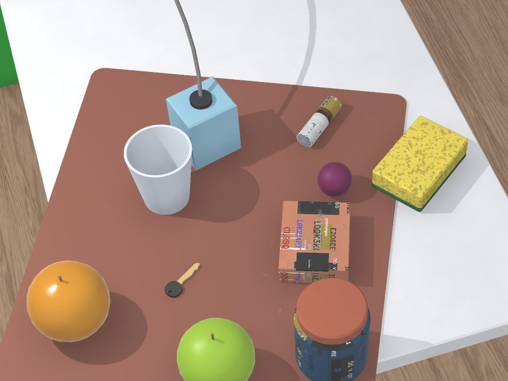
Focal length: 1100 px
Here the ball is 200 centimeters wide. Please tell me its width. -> About 3.9 centimeters, going by the photo. Is 200 centimeters a typo?
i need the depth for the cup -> Around 124.6 centimeters.
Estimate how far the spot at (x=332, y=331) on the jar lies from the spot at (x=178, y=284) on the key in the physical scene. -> Around 22.1 centimeters.
